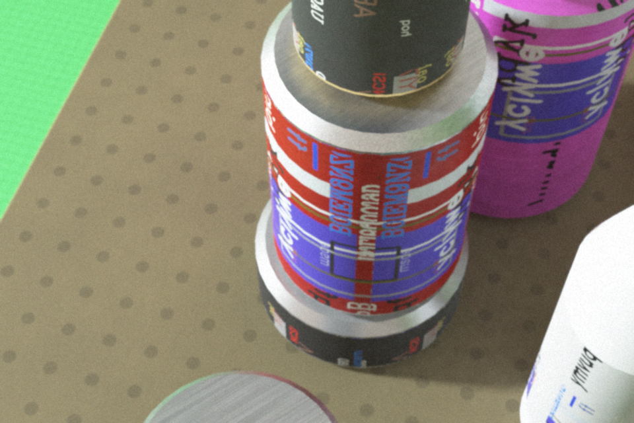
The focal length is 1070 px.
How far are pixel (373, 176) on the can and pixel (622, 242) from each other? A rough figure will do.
8 cm
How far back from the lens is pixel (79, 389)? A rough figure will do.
43 cm
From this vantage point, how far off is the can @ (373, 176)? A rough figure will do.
33 cm
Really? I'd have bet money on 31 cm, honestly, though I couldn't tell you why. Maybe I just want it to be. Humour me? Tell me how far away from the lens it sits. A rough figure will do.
33 cm
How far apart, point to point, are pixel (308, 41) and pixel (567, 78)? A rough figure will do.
12 cm
